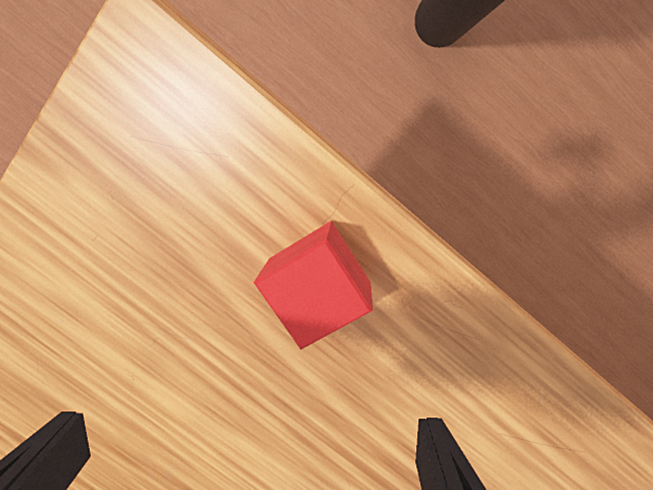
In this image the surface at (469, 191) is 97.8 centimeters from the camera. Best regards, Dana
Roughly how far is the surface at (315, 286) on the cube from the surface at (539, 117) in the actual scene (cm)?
approx. 90.5 centimeters
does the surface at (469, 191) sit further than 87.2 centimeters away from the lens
yes
